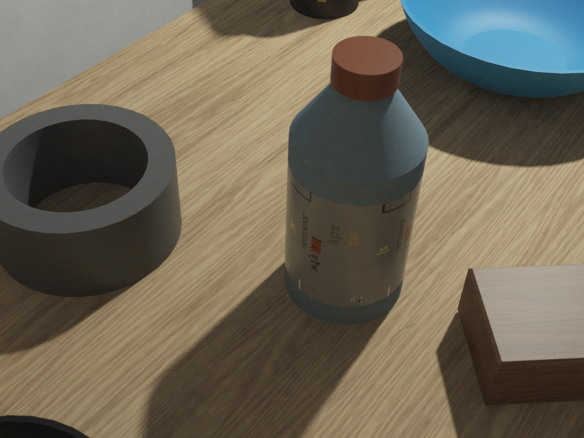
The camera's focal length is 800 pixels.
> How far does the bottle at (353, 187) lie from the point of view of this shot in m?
0.346 meters
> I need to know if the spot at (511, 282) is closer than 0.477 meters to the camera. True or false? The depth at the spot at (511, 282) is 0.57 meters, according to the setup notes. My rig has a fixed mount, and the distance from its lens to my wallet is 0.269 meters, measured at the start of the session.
false
